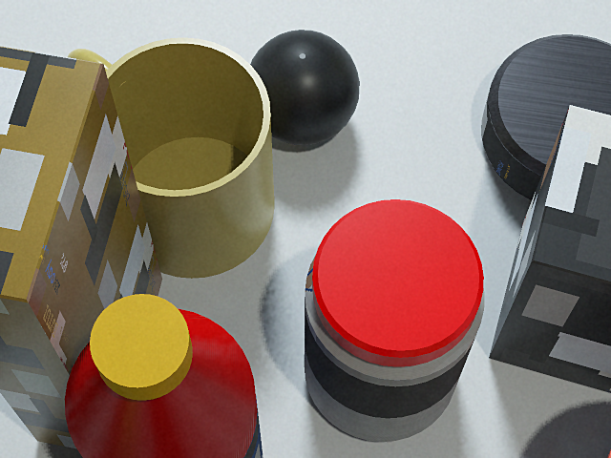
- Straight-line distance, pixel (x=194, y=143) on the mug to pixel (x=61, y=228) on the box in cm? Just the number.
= 22.1
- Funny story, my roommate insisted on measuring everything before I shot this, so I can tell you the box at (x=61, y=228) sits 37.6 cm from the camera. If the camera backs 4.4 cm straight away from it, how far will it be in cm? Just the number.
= 42
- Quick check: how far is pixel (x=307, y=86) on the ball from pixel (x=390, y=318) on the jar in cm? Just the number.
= 15.2
